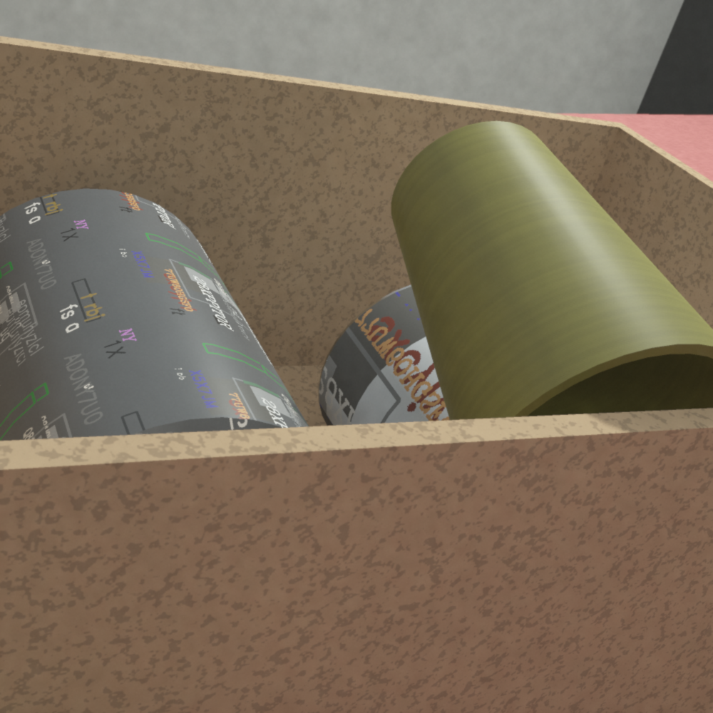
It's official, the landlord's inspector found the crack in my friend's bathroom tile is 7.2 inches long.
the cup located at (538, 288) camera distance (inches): 8.5
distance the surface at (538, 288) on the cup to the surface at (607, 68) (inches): 118.7
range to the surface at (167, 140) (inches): 12.9
